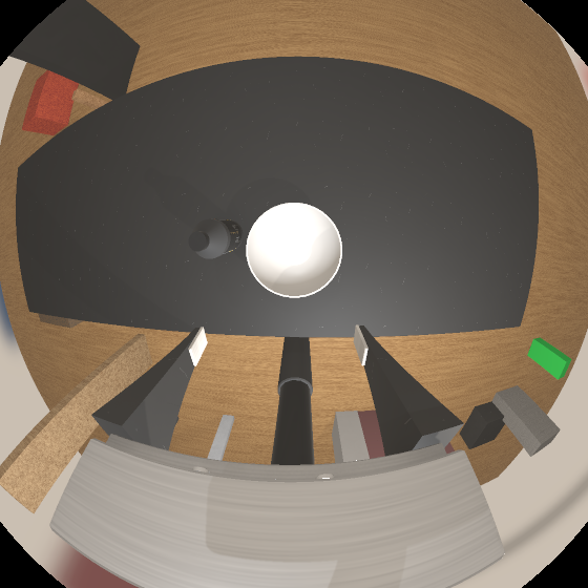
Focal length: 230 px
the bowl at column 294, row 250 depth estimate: 462 millimeters
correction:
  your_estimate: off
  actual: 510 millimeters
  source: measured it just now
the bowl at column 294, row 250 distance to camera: 510 millimeters
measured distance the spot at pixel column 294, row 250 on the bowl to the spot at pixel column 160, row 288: 372 millimeters
